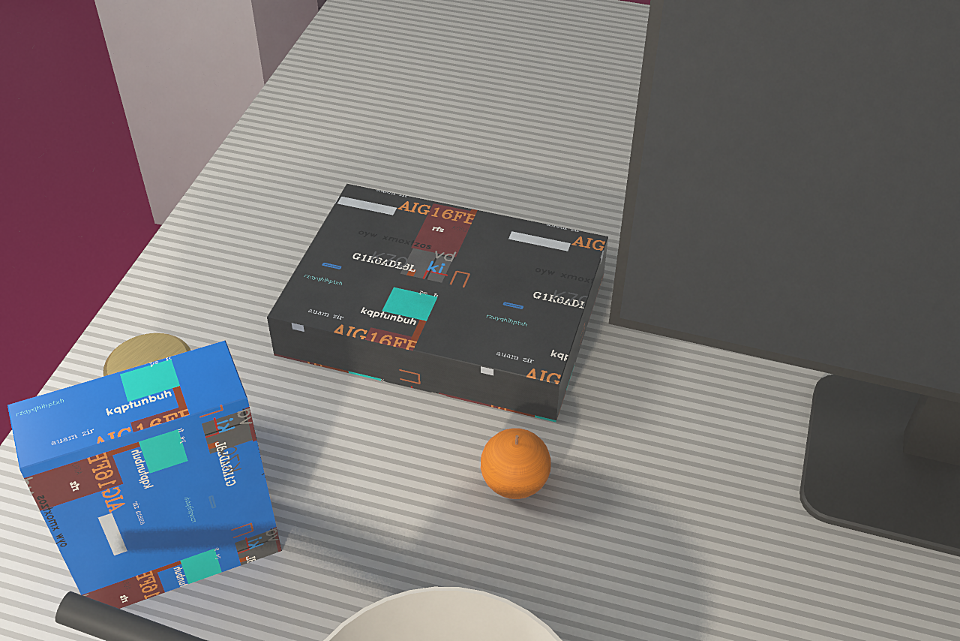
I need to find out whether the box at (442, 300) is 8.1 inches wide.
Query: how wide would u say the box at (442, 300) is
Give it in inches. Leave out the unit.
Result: 11.3
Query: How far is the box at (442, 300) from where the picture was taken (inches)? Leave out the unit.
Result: 42
